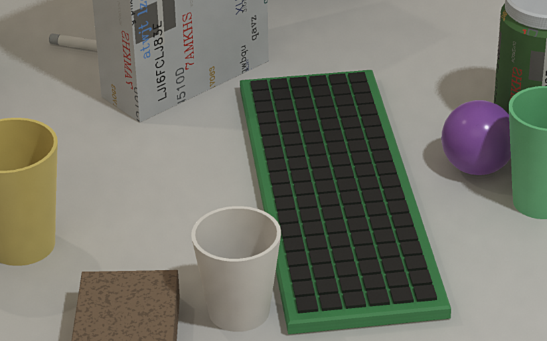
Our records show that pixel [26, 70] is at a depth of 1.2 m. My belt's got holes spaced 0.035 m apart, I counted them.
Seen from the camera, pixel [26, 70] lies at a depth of 1.2 m.
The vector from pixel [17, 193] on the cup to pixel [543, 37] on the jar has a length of 0.4 m.
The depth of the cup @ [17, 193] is 1 m.
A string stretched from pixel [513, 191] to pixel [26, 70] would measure 0.4 m.
